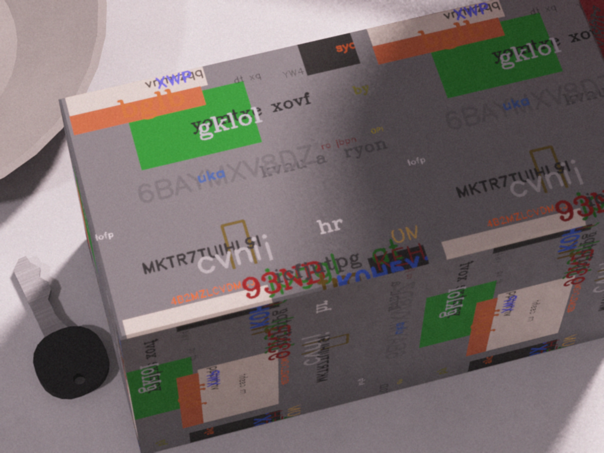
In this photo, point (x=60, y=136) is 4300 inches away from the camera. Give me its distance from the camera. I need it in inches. That 4300 inches doesn't fit this picture. I'd estimate 26.1 inches.
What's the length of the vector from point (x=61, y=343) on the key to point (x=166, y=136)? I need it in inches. 3.9 inches
